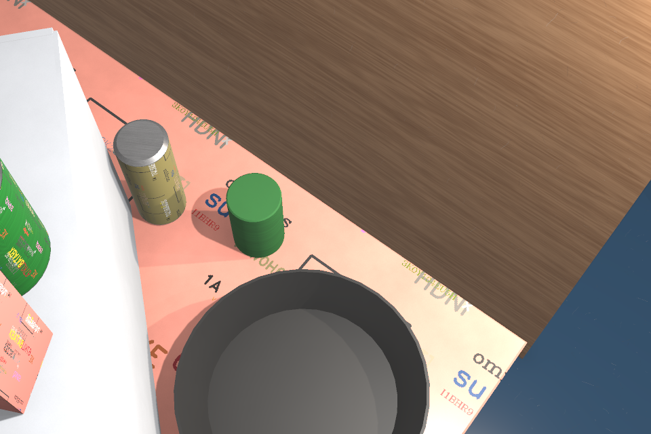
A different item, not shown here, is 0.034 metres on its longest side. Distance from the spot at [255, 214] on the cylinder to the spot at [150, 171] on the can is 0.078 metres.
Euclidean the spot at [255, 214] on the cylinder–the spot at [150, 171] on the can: 0.078 metres
